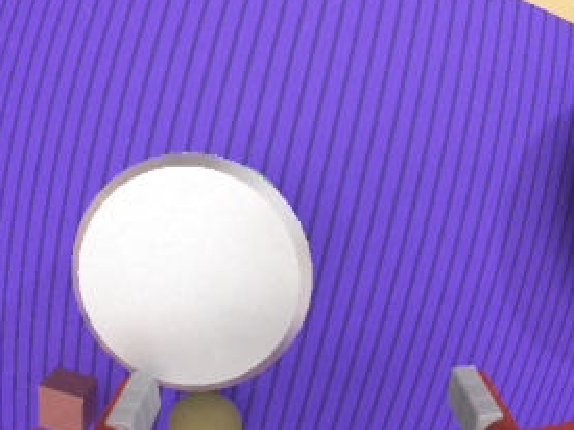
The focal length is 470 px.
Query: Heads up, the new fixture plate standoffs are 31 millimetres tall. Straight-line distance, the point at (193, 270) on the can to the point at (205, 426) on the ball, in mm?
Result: 120 millimetres
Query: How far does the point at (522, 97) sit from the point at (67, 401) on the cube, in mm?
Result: 304 millimetres
